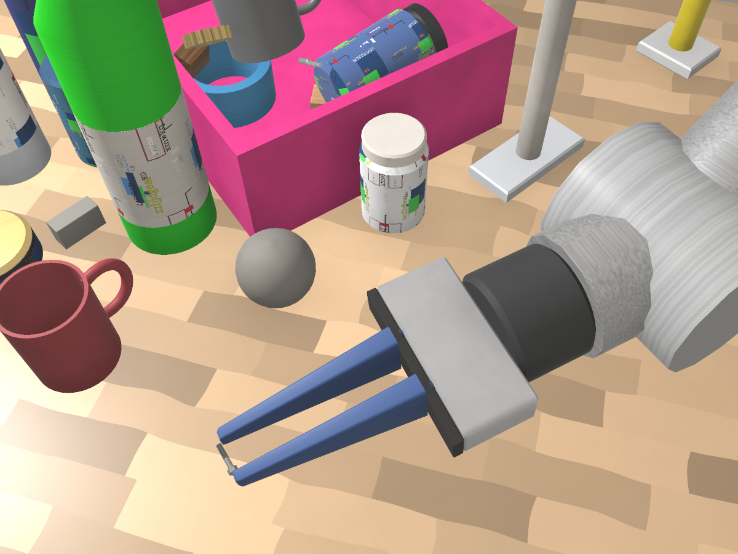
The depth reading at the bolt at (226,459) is 367 millimeters.
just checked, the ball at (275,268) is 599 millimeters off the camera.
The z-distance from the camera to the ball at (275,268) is 599 millimeters.
